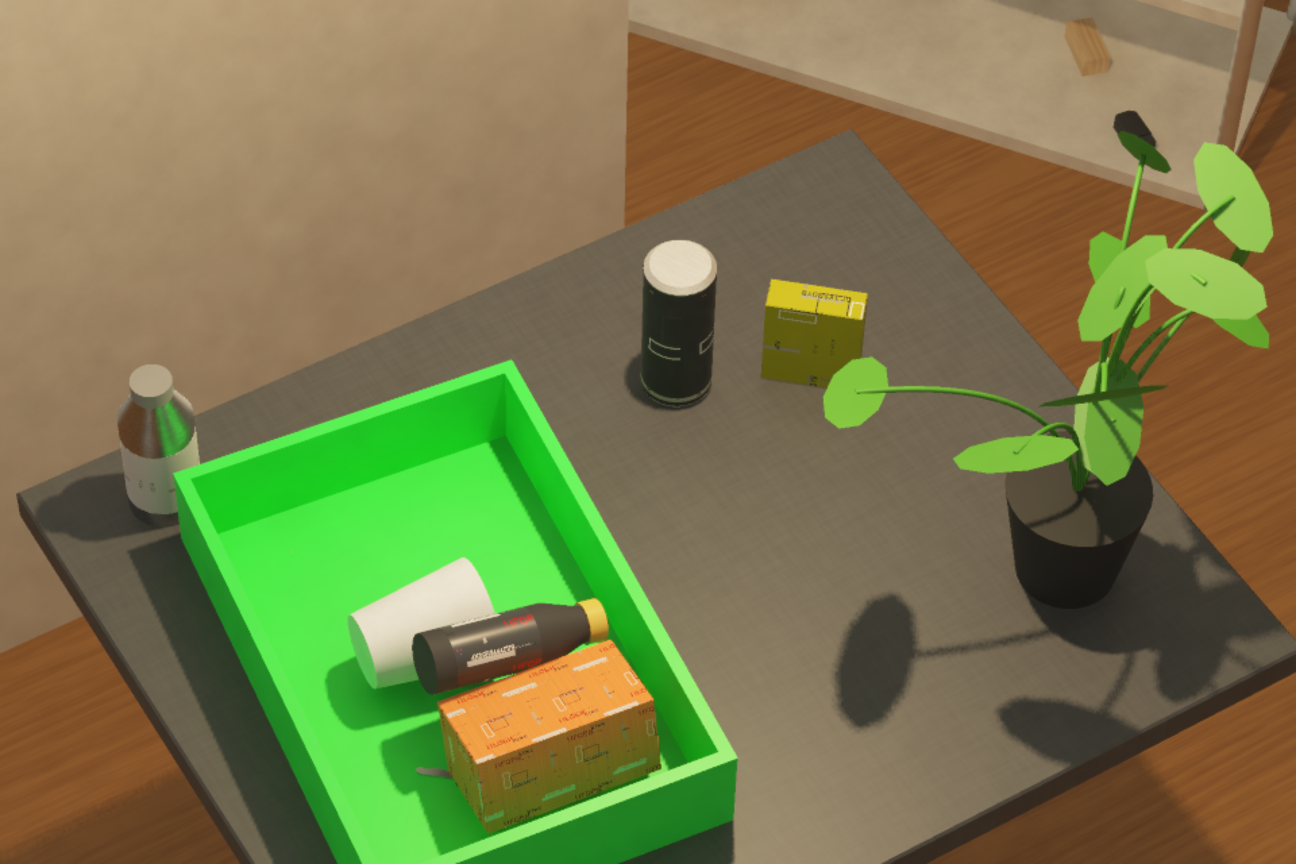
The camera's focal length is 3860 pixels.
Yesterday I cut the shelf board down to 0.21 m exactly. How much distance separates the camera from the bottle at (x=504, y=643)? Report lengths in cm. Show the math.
Real span ≈ 13.7 cm
Edges: (414, 666), (606, 618)
Apparent span = √((606 − 414)² + (666 − 618)²) = 198 px
Distance from the camera = focal length × real span ÷ apparent span = 3860 × 13.7 ÷ 198 = 267.1 cm
